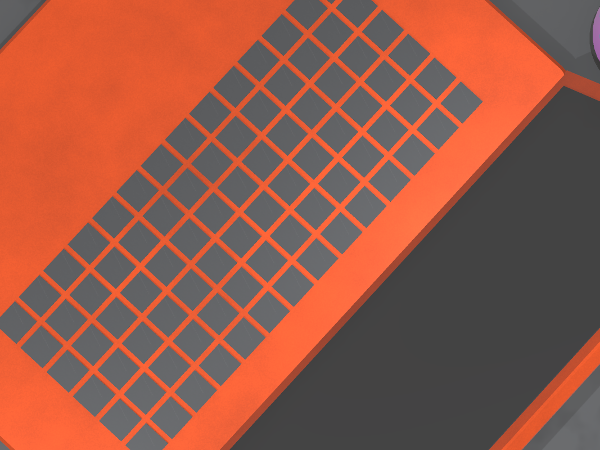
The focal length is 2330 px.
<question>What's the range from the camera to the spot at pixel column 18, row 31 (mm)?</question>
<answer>1253 mm</answer>
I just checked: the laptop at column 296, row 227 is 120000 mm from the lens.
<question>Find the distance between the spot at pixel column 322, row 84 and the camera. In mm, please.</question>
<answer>1247 mm</answer>
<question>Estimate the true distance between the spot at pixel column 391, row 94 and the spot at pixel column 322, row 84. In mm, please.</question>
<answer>37 mm</answer>
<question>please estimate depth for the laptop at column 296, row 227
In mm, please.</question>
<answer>120000 mm can't be right. It looks like about 1242 mm.</answer>
